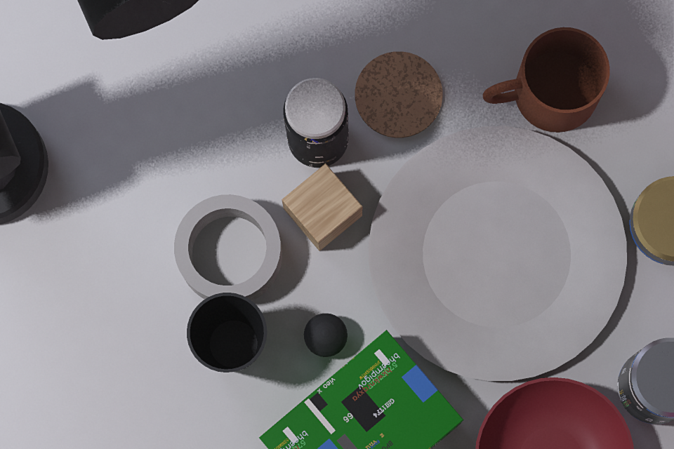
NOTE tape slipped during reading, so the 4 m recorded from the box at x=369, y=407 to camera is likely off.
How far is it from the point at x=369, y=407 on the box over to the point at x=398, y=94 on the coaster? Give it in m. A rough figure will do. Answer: Around 0.3 m.
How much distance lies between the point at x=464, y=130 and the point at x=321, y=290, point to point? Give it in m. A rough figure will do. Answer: Around 0.2 m.
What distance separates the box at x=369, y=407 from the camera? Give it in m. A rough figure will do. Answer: Around 1.9 m.
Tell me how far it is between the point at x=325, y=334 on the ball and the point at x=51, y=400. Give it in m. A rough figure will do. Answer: Around 0.3 m.
